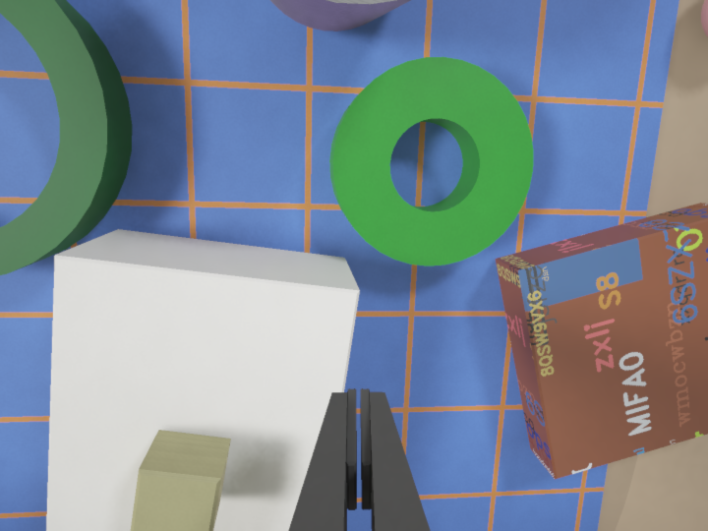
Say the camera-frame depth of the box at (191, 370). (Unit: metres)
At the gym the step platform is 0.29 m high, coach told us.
0.147 m
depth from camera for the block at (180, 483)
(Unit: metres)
0.131 m
